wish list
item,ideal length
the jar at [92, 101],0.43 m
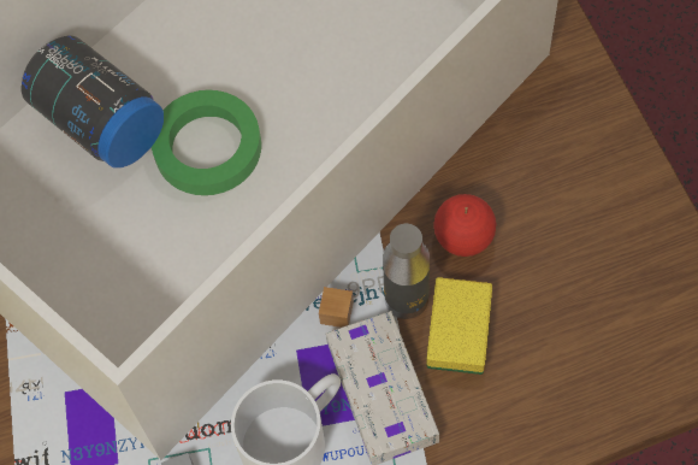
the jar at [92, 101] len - 0.15 m
